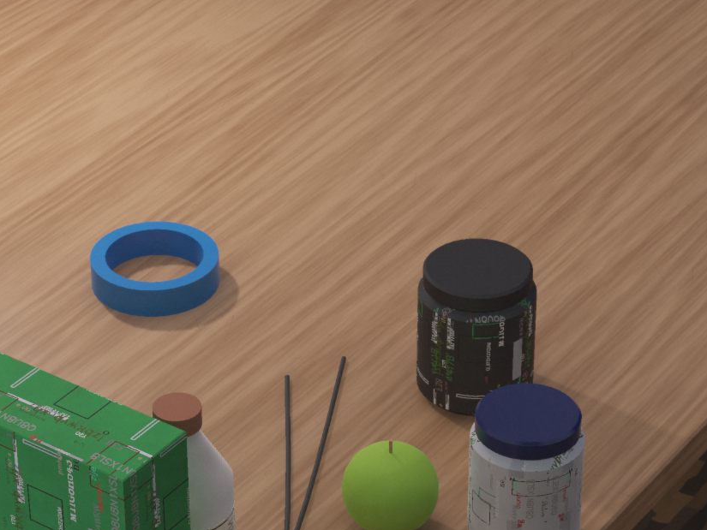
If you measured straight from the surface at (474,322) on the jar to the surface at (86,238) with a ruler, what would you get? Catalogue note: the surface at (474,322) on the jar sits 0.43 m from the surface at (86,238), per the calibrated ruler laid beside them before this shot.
I get 0.43 m.

